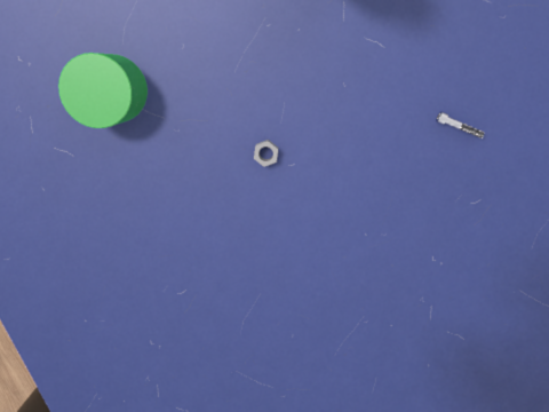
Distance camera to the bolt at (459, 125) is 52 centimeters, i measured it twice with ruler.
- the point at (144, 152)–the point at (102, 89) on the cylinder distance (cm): 9.2
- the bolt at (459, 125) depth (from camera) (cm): 52
